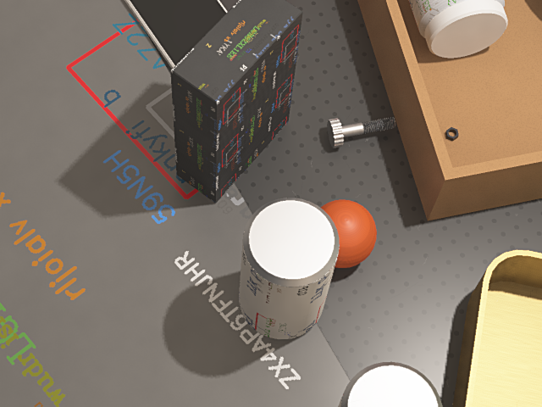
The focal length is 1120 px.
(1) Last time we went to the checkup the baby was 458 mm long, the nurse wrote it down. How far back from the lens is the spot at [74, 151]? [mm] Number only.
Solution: 916
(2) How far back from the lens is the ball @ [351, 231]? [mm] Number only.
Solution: 842
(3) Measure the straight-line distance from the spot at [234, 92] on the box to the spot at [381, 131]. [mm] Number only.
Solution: 204
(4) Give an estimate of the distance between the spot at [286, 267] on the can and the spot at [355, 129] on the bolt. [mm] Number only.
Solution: 206
